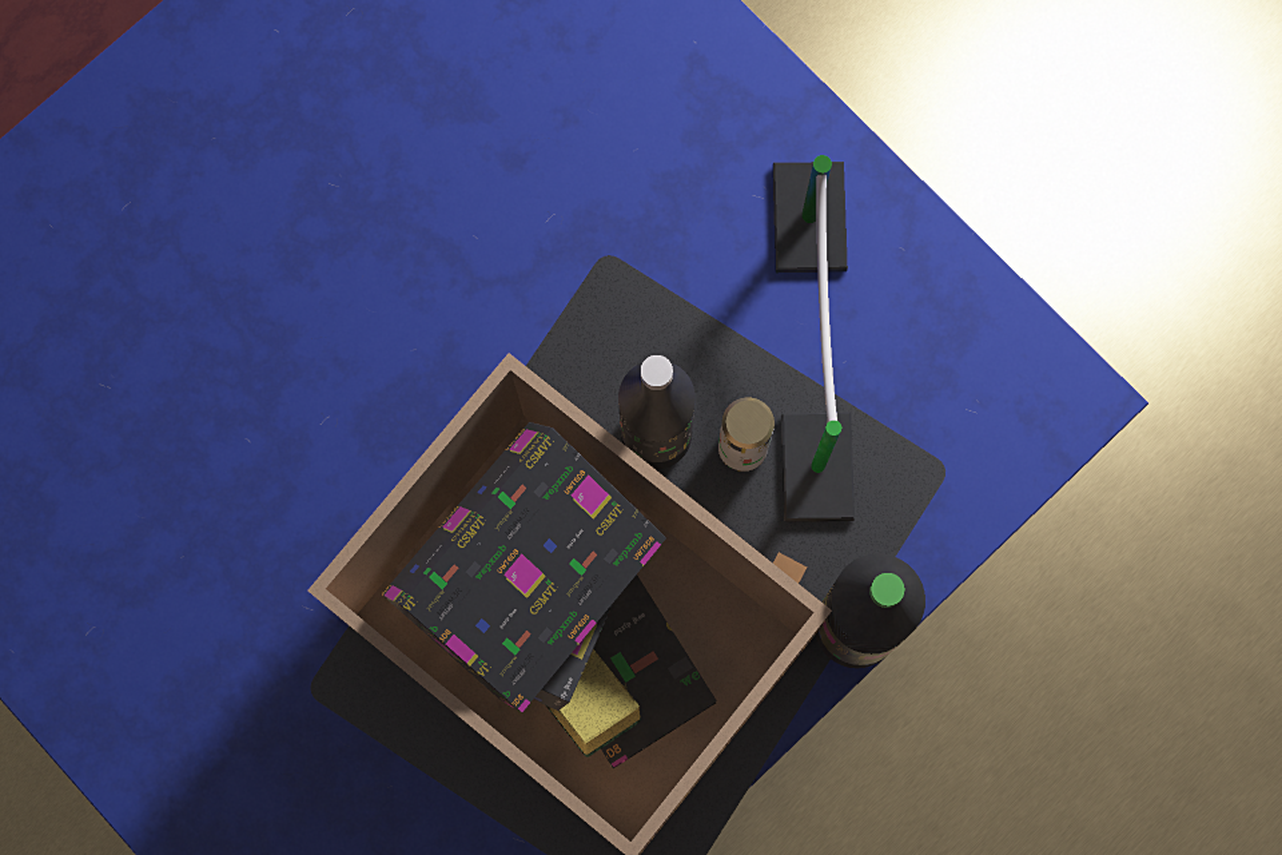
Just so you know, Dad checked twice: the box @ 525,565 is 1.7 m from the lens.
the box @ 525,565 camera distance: 1.7 m.
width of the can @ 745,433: 0.04 m.
